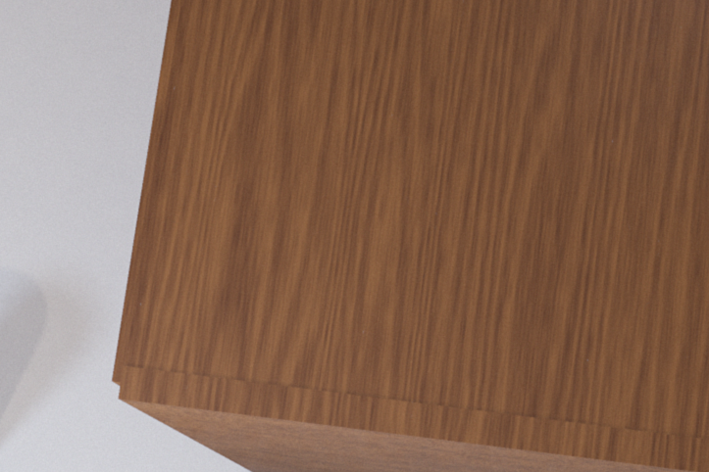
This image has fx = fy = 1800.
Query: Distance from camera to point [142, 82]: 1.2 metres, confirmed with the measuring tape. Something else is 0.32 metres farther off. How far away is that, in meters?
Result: 1.52
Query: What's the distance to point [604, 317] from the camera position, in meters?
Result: 0.652
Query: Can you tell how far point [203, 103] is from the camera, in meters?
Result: 0.674
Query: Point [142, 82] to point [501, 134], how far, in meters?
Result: 0.572
